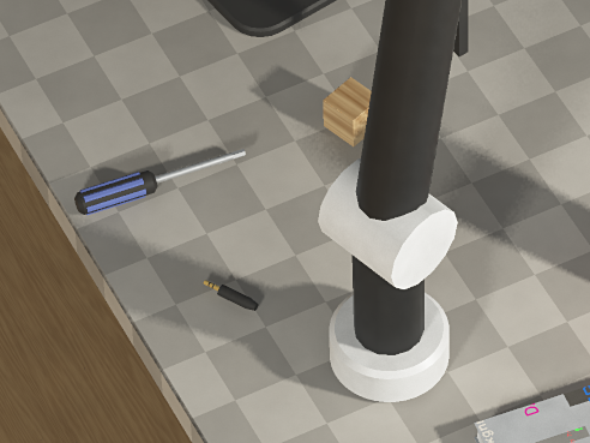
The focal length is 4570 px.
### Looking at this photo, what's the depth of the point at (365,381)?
About 3.22 meters.

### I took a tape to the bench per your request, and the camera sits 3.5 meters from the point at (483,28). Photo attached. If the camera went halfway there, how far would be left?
1.75 meters.

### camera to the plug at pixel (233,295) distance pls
About 3.33 meters.

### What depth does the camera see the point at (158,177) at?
About 3.4 meters.

